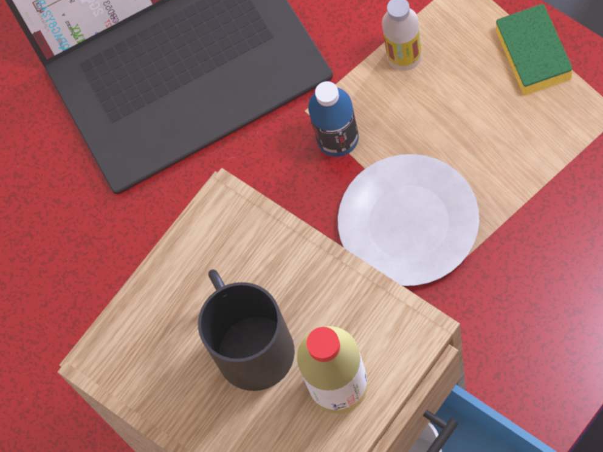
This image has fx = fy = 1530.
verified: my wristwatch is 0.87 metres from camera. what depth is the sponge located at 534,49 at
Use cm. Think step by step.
Actual span ≈ 7.8 cm
Opposite edges: (509, 60), (558, 38)
Span in pixels = √((558 − 509)² + (60 − 38)²) = 54 px
Distance from the camera = focal length × actual span / span in pixels = 1530 × 7.8 / 54 = 221.0 cm
